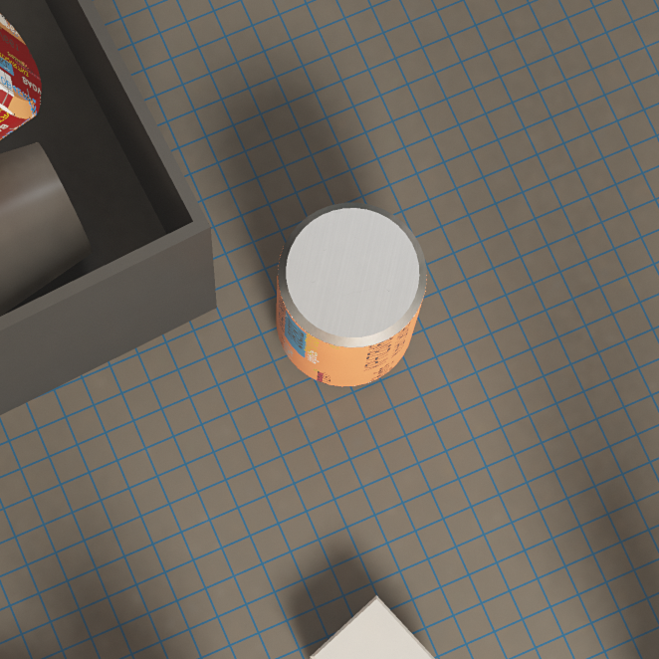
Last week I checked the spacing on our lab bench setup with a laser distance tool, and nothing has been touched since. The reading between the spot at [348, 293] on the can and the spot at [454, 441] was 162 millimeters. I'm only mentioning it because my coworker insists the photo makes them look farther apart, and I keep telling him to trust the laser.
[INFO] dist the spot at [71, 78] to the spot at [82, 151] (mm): 50
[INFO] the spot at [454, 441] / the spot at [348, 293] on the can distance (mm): 162
